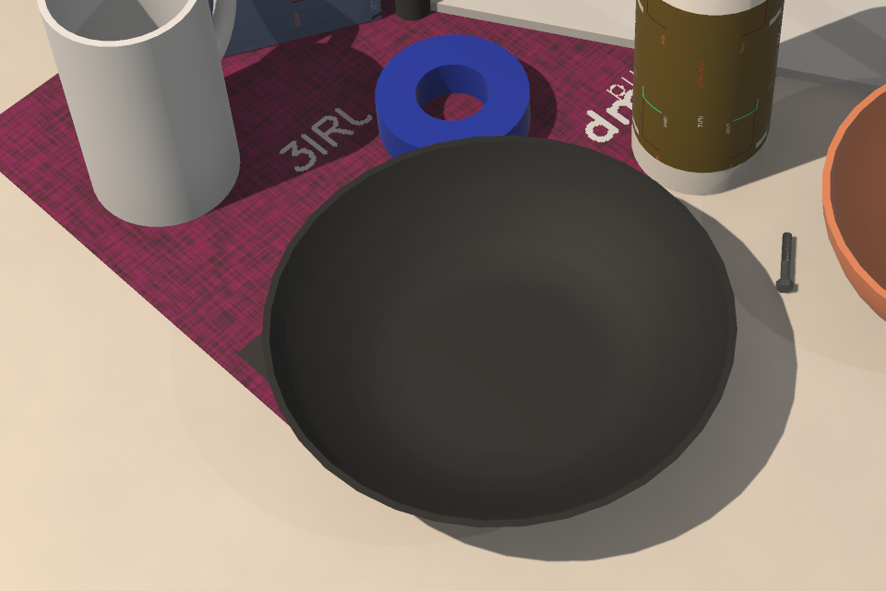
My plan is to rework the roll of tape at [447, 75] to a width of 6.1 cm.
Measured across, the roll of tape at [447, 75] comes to 6.7 cm.
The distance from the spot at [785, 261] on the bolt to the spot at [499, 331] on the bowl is 12.2 cm.
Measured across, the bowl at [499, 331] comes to 18.4 cm.
